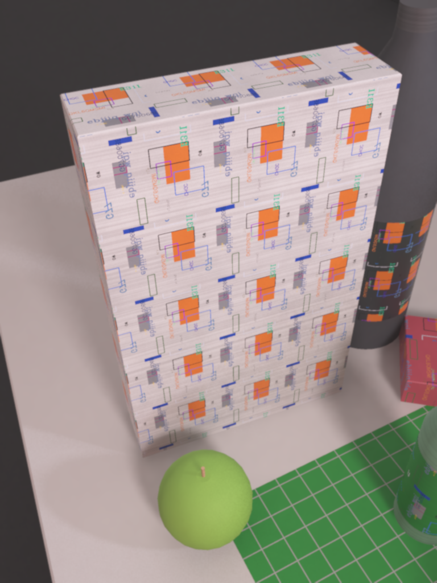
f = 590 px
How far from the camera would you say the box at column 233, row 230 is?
About 376 mm from the camera.
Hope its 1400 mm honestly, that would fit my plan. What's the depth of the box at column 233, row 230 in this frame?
Close to 376 mm.
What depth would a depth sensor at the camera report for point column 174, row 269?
The depth is 379 mm.
